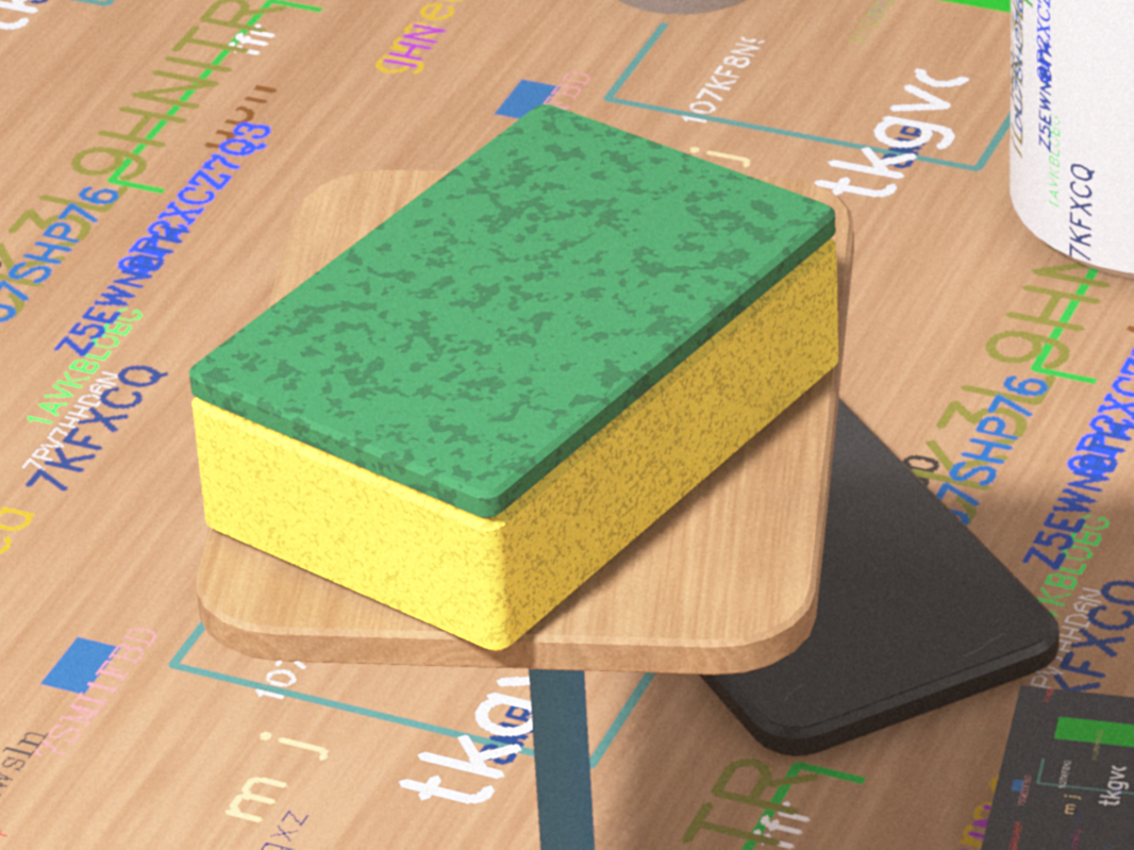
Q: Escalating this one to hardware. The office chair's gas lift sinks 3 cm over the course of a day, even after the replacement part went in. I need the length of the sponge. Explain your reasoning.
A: Depth ≈ 91.5 cm
Opposite edges: (287, 560), (738, 172)
Span in the image = √((738 − 287)² + (560 − 172)²) = 595 px
Focal length ≈ 4950 px
Real span = depth × span in the image / focal length = 91.5 × 595 / 4950 = 11.0 cm
